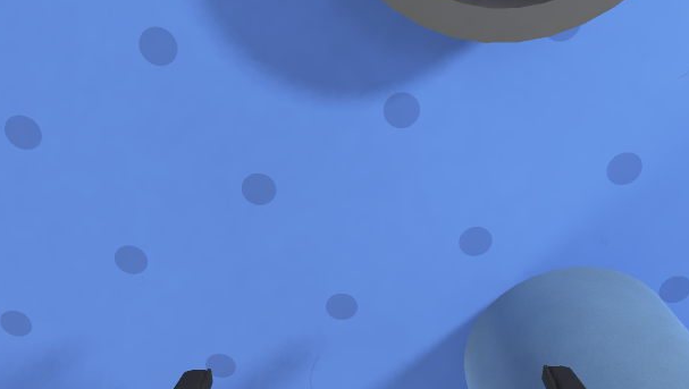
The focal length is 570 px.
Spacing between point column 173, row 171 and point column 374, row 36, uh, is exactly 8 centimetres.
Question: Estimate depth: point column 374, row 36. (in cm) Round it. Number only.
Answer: 17

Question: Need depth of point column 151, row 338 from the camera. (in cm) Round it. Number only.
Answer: 22

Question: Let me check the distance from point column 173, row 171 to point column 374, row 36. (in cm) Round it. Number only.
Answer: 8

